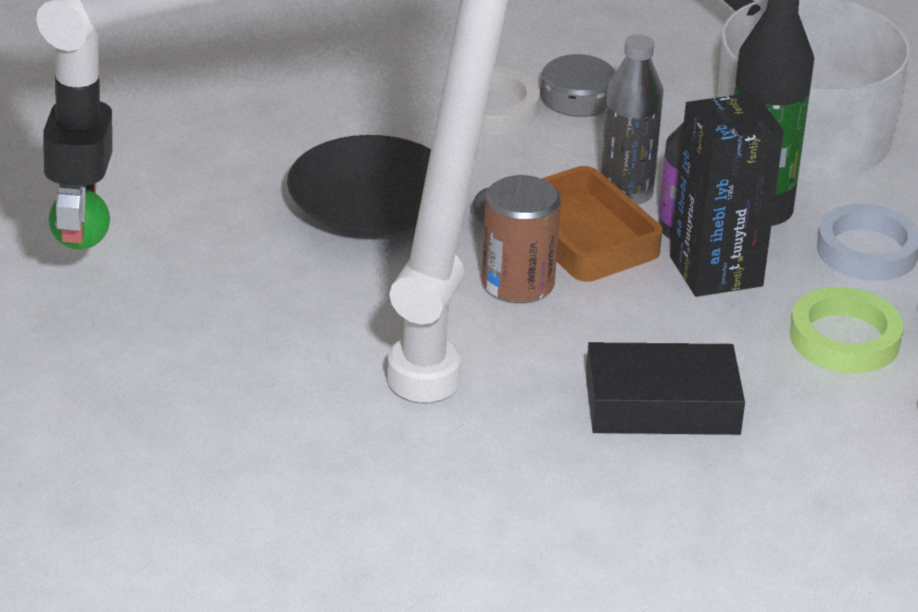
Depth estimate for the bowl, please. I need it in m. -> 2.61
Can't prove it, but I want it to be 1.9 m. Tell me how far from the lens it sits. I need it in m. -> 2.61
